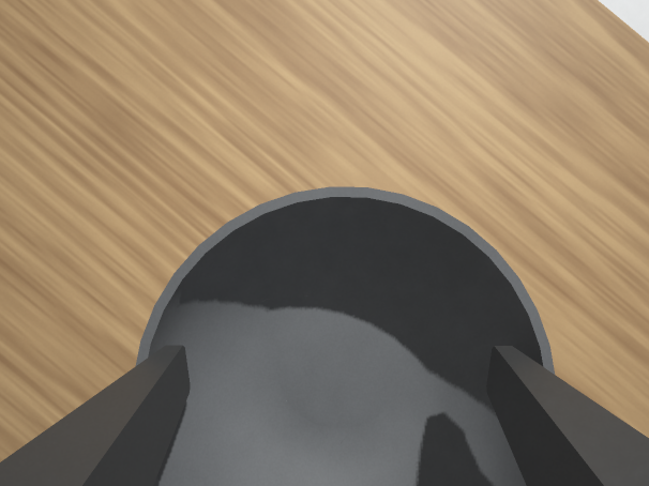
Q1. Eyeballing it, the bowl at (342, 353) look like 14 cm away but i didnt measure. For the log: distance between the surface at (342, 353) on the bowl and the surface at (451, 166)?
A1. 8.3 cm

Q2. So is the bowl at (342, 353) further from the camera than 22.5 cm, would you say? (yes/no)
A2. no

